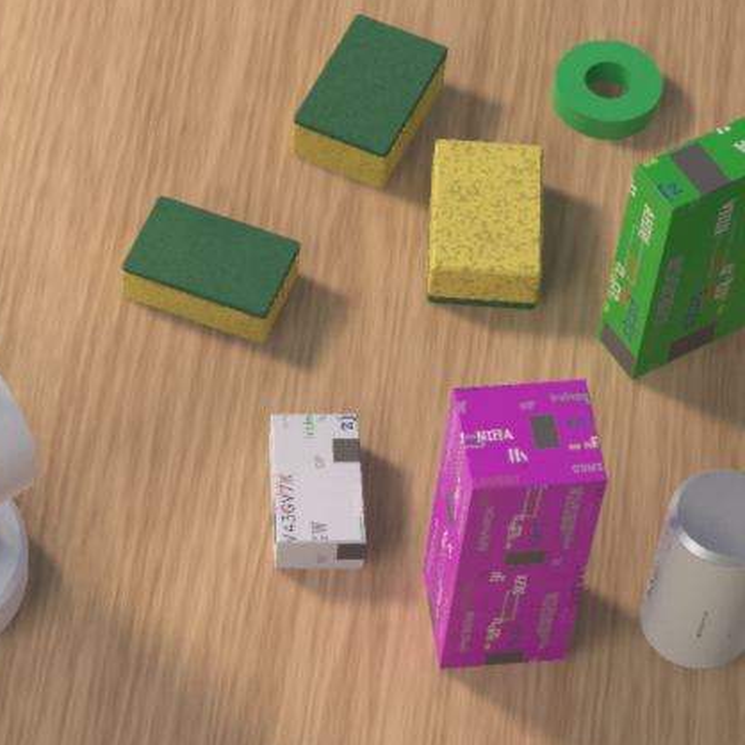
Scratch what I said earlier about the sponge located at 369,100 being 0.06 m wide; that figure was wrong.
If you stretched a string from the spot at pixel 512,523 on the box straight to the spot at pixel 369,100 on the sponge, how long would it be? It's about 0.42 m.
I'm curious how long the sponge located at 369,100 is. Roughly 0.11 m at its longest.
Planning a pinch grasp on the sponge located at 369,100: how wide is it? Close to 0.07 m.
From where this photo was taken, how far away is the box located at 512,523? 1.85 m or so.
